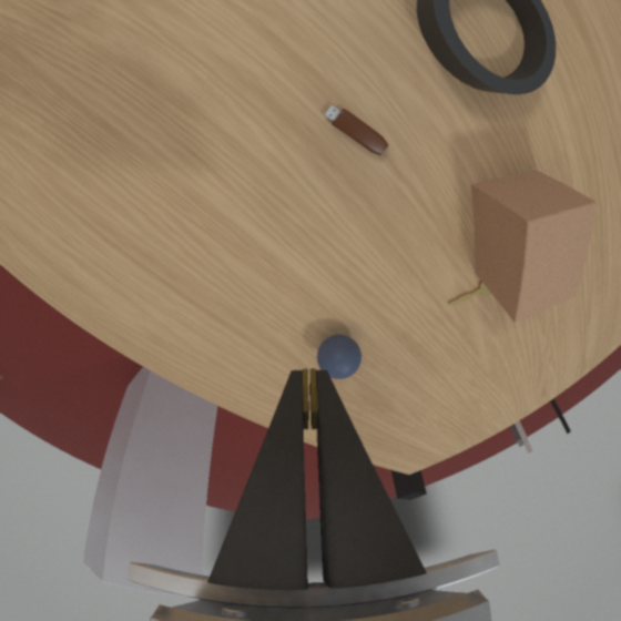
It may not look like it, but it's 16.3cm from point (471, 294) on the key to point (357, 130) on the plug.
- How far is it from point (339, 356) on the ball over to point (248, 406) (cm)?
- 14.8 cm
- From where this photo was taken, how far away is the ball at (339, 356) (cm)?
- 21.5 cm
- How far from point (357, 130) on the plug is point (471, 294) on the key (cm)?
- 16.3 cm
